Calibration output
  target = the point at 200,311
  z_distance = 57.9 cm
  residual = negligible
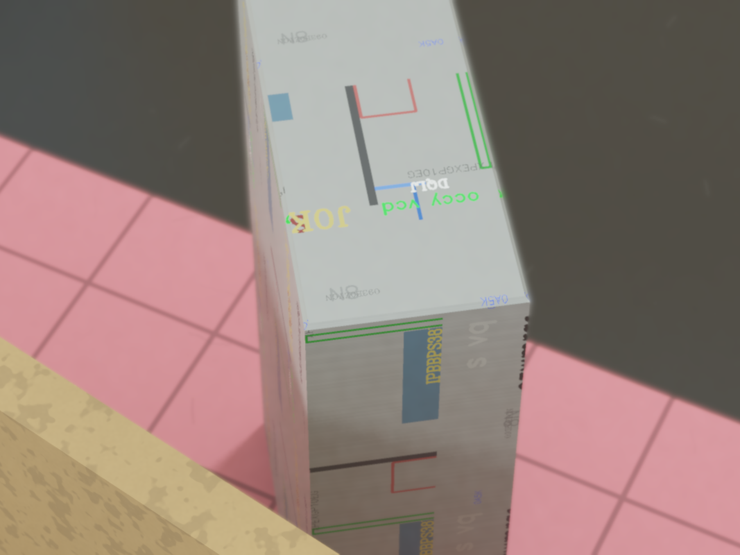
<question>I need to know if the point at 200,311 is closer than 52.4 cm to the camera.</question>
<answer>no</answer>
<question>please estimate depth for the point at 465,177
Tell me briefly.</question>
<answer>The depth is 38.9 cm.</answer>
